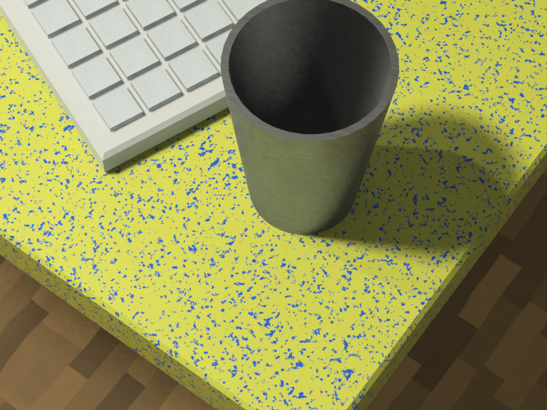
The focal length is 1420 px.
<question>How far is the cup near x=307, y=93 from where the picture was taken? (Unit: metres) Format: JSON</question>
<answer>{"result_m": 0.593}</answer>
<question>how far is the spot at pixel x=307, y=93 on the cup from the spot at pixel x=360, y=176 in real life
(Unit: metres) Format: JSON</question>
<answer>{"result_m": 0.045}</answer>
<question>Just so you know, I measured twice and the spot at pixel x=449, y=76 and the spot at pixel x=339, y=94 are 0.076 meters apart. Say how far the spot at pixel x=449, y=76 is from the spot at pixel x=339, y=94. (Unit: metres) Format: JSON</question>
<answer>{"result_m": 0.076}</answer>
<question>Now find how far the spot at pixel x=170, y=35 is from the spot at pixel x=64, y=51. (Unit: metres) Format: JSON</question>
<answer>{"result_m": 0.047}</answer>
